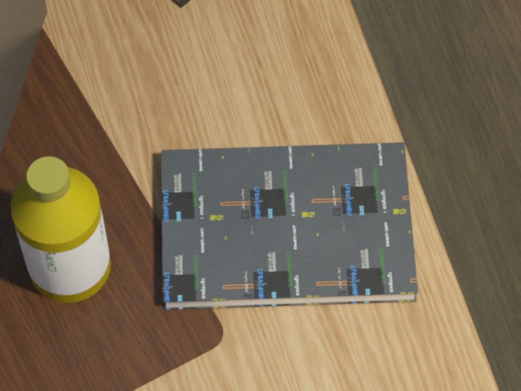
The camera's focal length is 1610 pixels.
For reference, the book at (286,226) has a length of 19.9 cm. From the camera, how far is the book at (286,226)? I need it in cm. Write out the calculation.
Real span ≈ 19.9 cm (given)
Edge pixels: (162, 230), (411, 221)
Apparent span = √((411 - 162)² + (230 - 221)²) = 249 px
Distance from the camera = focal length · real span / apparent span = 1610 · 19.9 / 249 = 128.7 cm
